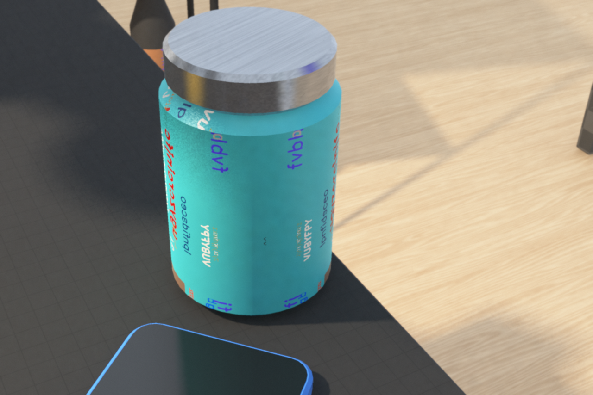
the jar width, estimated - 6 centimetres.
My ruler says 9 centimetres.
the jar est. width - 9 centimetres.
